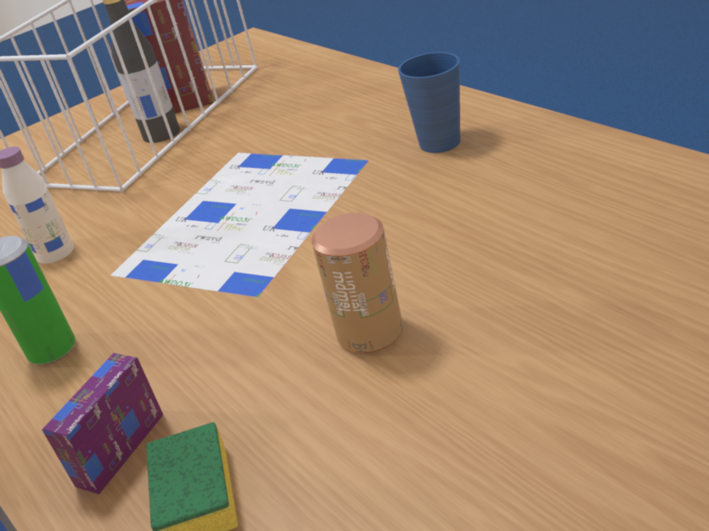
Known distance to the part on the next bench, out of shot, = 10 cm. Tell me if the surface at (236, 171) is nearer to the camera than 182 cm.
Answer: Yes
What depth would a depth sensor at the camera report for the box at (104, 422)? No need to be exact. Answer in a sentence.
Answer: In camera coordinates, the box at (104, 422) has a depth of 70 cm.
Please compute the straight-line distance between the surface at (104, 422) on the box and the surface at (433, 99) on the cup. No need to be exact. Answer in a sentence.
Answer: The straight-line distance between the surface at (104, 422) on the box and the surface at (433, 99) on the cup is 57 cm.
